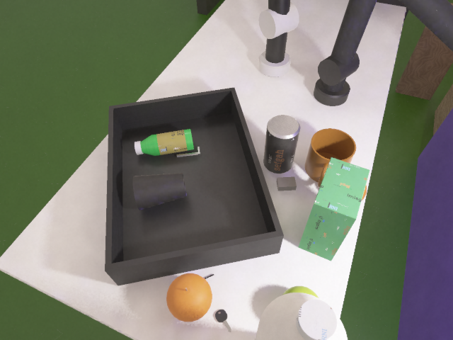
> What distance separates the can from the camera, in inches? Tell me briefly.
The z-distance from the camera to the can is 25.5 inches.
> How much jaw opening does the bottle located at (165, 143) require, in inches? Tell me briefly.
The bottle located at (165, 143) measures 1.8 inches across.
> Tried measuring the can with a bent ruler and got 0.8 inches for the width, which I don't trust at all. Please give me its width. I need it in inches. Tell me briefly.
Width-wise, the can comes in at 2.5 inches.
